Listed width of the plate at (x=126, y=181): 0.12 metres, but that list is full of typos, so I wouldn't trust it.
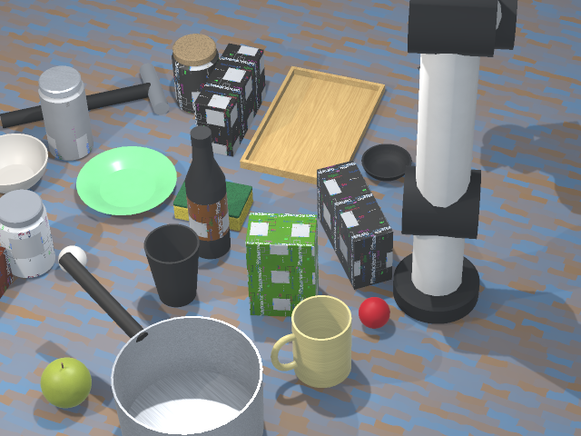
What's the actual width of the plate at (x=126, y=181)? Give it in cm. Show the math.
Distance ≈ 233.6 cm
Edge pixels: (76, 180), (175, 180)
Size in the image = 175 - 76 = 99 px
Focal length ≈ 1470 px
Actual size = distance * size in the image / focal length = 233.6 * 99 / 1470 = 15.7 cm
